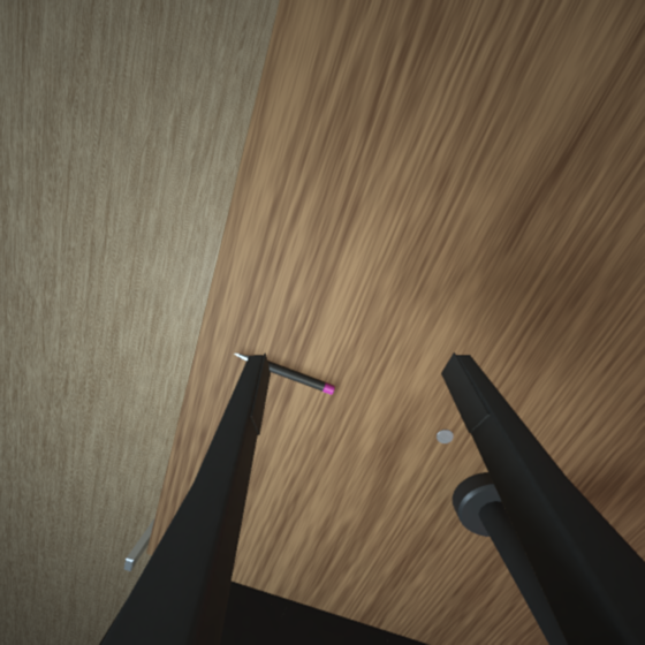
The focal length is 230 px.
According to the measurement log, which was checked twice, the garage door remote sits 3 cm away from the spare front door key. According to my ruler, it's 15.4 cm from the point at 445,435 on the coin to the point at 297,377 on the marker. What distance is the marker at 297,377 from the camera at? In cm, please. ~20.9 cm.
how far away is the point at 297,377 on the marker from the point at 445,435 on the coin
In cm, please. 15.4 cm.
